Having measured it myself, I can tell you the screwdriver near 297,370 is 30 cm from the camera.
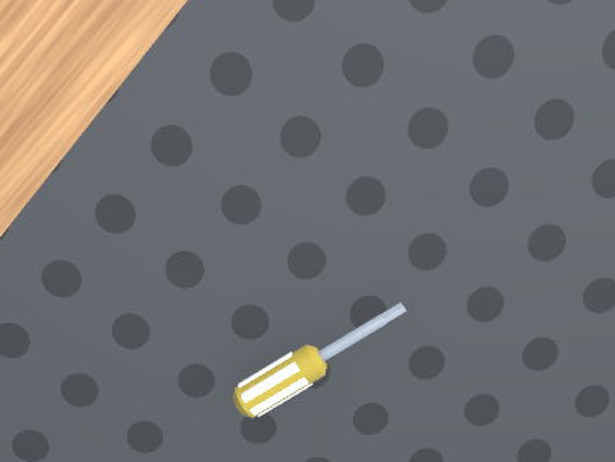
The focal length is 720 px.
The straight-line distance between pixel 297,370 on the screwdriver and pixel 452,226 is 9 cm.
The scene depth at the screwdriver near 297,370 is 30 cm.
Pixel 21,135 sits 28 cm from the camera.
